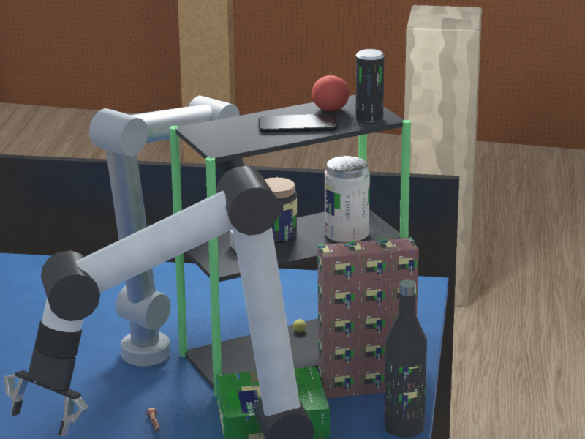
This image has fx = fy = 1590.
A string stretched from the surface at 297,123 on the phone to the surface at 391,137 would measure 302 cm.
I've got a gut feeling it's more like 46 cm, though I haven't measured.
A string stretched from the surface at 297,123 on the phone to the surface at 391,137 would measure 302 cm.
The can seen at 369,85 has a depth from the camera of 301 cm.
